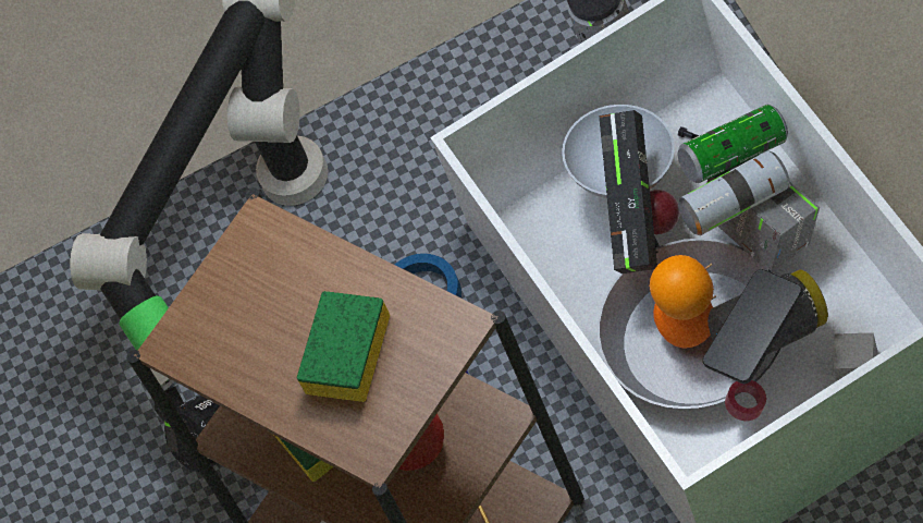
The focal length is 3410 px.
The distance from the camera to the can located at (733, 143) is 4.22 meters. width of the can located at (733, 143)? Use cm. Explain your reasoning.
Depth = 422.0 cm, as given
Edge pixels: (724, 125), (741, 162)
Size in pixels = √((741 - 724)² + (162 - 125)²) = 41 px
Physical size = depth · size in pixels / focal length = 422.0 · 41 / 3410 = 5.1 cm
